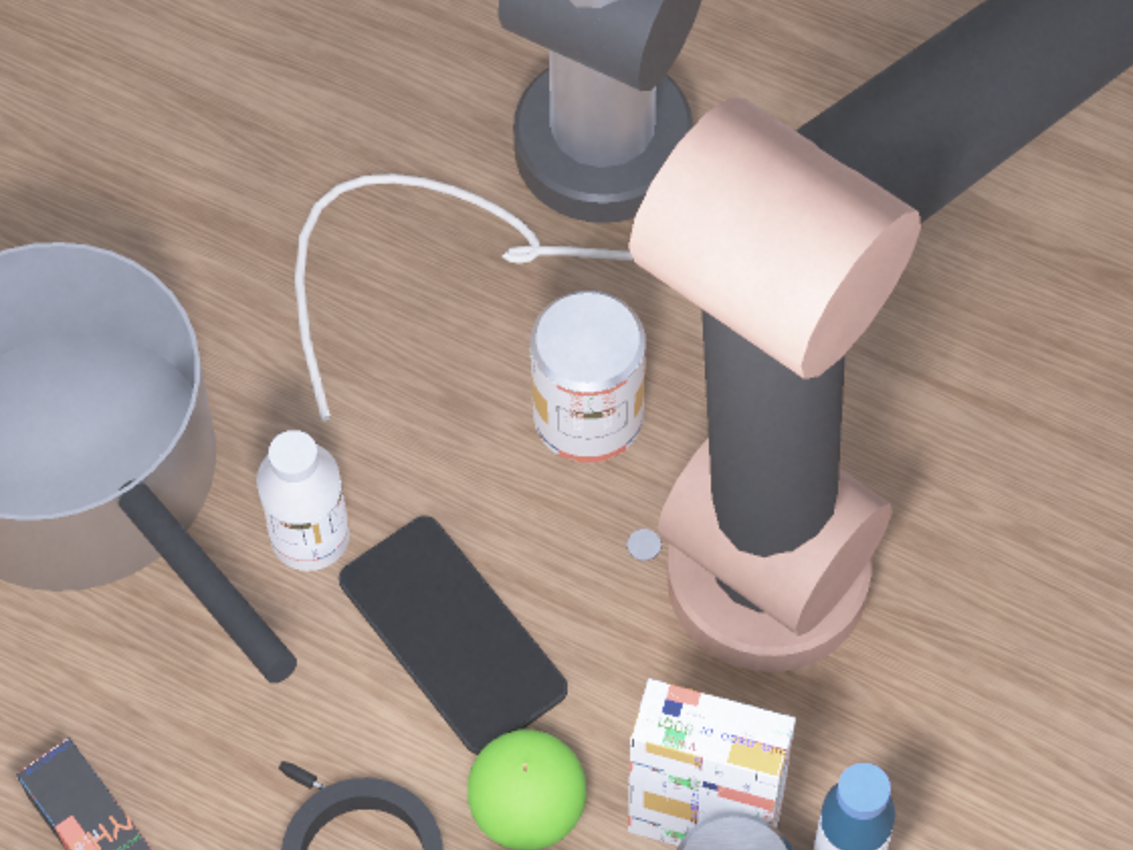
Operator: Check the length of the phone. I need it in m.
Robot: 0.16
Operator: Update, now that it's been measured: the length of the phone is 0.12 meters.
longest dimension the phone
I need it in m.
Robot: 0.12
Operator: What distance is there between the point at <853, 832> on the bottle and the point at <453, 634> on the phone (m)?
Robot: 0.23
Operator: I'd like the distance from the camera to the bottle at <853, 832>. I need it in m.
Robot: 1.27
